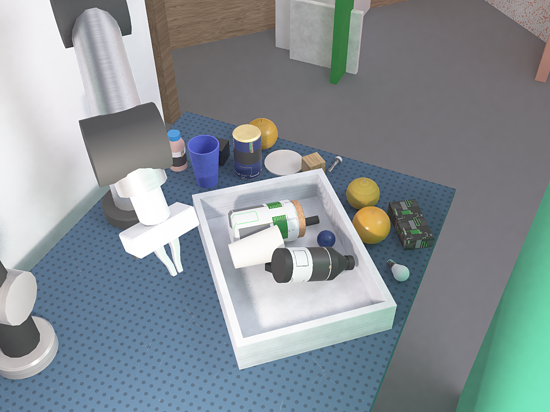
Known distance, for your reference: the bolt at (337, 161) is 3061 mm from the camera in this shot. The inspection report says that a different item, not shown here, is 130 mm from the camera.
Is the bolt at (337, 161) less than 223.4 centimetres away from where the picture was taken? no
